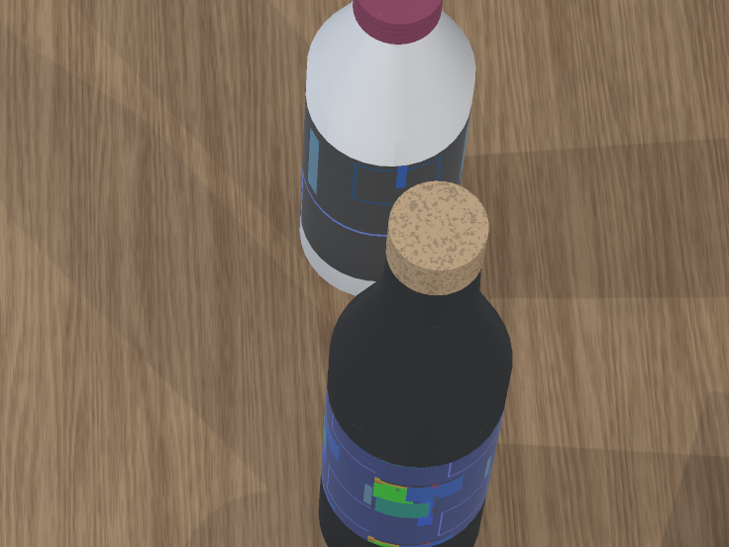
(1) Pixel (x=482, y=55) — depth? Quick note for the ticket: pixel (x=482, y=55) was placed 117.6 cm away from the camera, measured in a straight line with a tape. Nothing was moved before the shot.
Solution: 117.6 cm
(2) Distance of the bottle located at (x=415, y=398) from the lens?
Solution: roughly 93.8 cm
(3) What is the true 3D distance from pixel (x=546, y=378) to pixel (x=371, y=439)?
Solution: roughly 16.7 cm
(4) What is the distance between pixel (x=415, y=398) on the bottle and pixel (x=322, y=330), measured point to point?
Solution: roughly 18.5 cm
